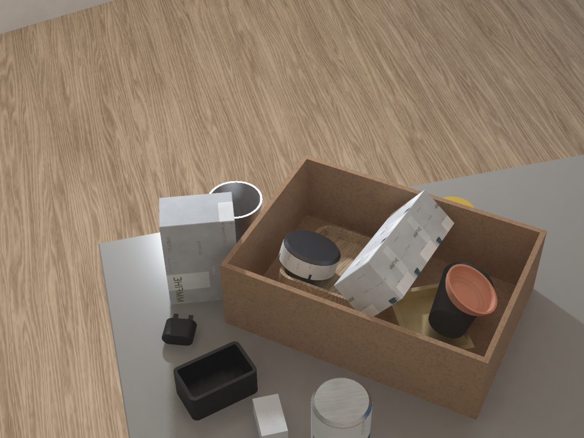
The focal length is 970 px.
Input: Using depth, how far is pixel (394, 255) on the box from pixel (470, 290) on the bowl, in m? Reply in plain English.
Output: Close to 0.13 m.
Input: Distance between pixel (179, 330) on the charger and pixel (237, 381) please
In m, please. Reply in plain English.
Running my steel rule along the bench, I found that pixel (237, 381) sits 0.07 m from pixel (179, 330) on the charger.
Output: It's 0.07 m.
